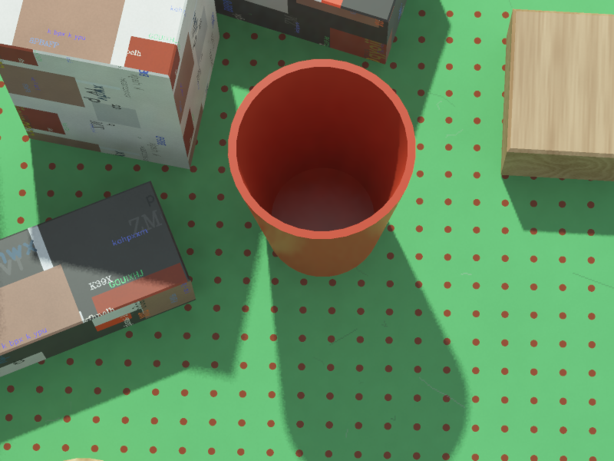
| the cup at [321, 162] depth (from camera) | 90.4 cm |
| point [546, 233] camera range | 90.6 cm |
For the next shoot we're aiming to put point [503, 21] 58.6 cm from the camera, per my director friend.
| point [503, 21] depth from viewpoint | 93 cm |
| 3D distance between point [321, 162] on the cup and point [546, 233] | 9.8 cm |
